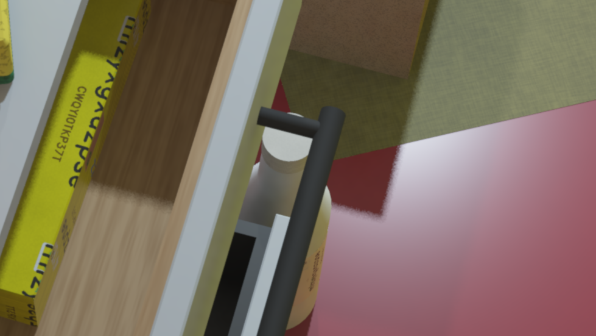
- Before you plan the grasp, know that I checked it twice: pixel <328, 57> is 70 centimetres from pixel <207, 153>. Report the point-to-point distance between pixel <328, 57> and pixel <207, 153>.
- 70 centimetres
